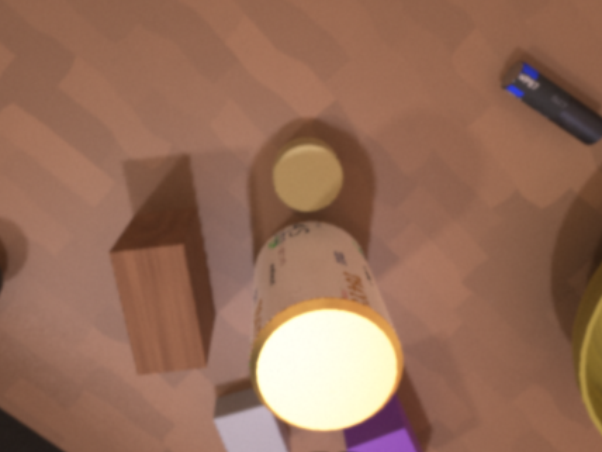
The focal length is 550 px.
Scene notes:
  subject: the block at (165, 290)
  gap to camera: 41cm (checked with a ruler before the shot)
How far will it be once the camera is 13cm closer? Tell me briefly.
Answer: That would be 28cm.
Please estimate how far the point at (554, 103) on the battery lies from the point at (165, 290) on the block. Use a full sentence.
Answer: A string stretched from the point at (554, 103) on the battery to the point at (165, 290) on the block would measure 33.3cm.
